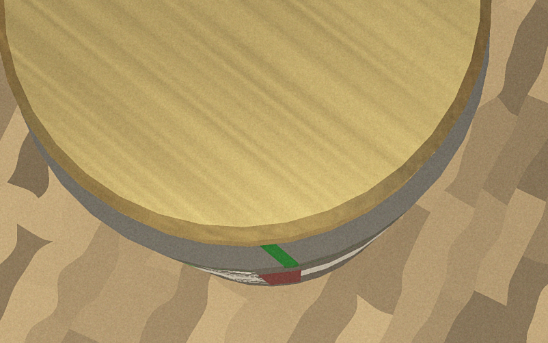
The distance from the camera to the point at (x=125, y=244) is 288 mm.
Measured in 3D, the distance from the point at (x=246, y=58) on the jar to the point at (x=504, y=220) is 166 mm.
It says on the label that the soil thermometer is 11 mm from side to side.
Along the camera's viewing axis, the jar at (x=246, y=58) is 140 mm out.
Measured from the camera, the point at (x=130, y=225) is 155 mm away.
